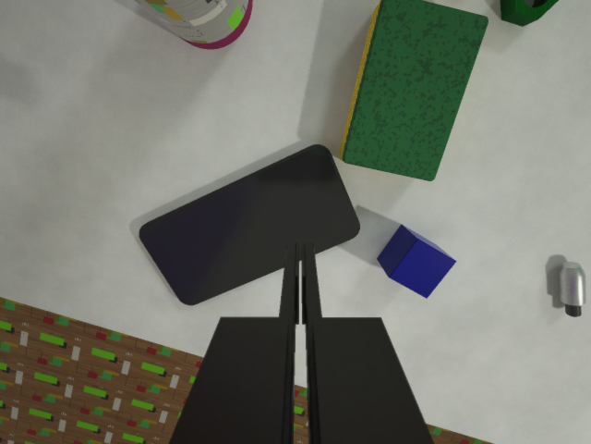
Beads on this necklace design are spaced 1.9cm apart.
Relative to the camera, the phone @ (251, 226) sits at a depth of 22.4cm.
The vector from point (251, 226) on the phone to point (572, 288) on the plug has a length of 24.9cm.
